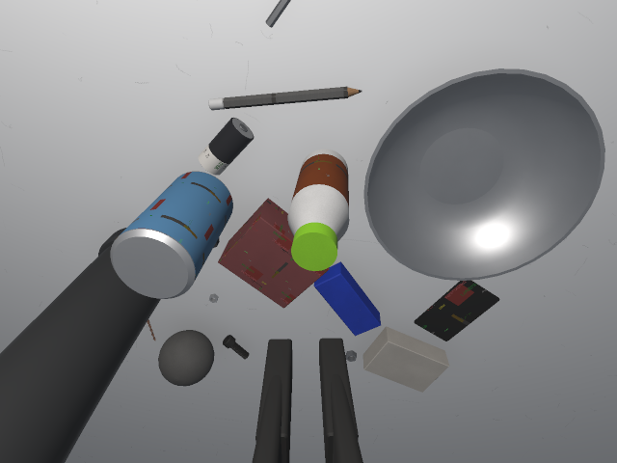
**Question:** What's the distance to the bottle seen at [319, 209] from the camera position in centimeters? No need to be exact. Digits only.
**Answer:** 25

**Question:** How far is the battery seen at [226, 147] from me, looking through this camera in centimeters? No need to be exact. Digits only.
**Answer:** 33

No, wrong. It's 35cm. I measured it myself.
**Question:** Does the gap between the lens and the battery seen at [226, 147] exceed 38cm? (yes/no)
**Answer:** No.

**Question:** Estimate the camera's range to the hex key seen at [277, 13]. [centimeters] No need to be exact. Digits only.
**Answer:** 31

